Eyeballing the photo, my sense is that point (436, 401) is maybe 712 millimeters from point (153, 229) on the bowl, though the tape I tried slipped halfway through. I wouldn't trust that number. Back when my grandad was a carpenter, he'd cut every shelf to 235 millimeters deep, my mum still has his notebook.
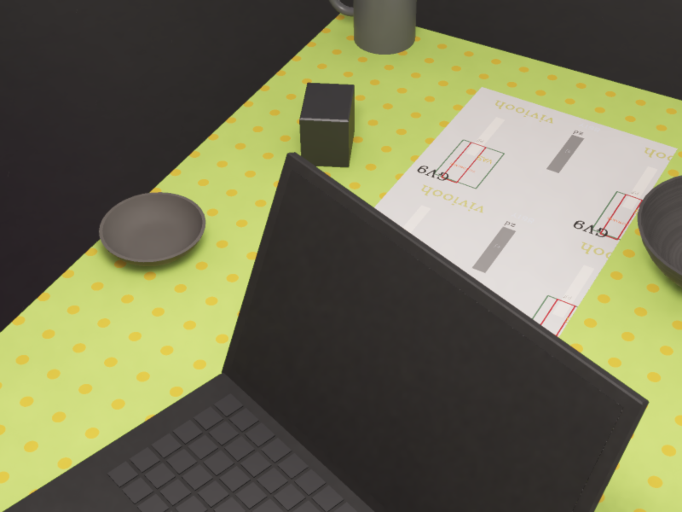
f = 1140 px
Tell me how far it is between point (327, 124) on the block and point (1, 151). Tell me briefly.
~1802 millimeters
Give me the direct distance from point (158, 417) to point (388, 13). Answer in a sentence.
It comes to 545 millimeters.
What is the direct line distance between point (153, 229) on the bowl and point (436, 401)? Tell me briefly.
About 386 millimeters, straight-line.
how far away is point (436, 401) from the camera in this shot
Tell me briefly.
Somewhere near 737 millimeters.
